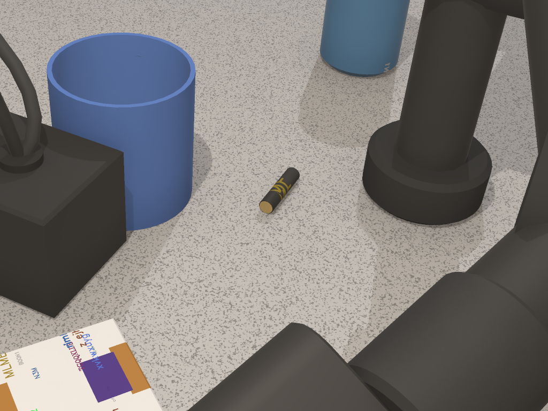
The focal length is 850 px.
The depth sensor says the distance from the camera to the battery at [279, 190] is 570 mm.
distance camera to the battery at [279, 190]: 570 mm
